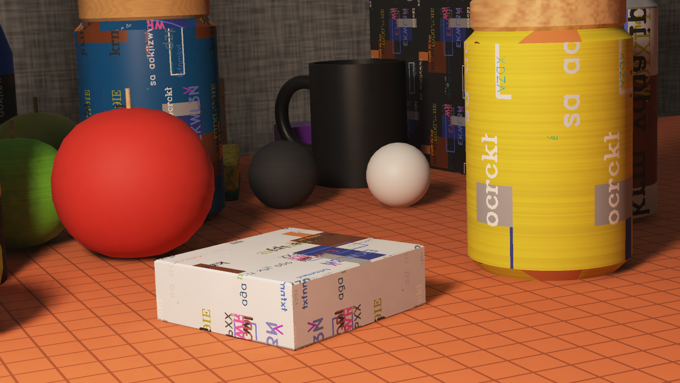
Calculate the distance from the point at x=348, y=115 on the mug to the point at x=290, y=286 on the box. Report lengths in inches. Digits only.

15

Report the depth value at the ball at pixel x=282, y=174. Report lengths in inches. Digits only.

28.3

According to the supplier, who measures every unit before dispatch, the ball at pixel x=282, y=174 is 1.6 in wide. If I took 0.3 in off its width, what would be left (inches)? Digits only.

1.3

